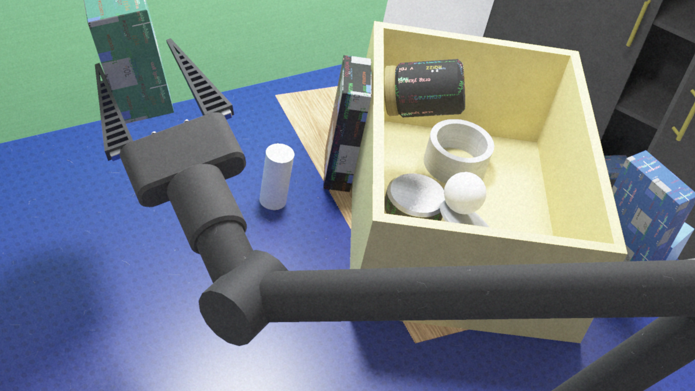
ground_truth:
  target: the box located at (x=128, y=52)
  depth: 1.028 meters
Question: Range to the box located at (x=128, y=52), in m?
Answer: 1.028 meters

